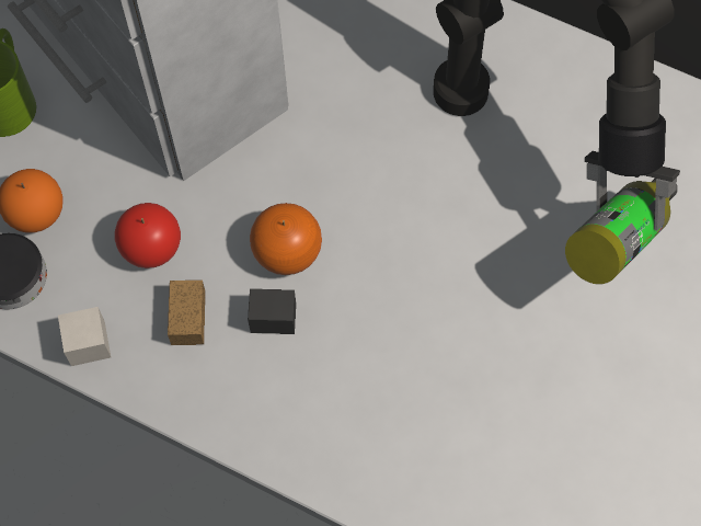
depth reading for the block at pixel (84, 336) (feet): 5.4
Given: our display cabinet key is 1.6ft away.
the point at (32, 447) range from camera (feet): 7.8
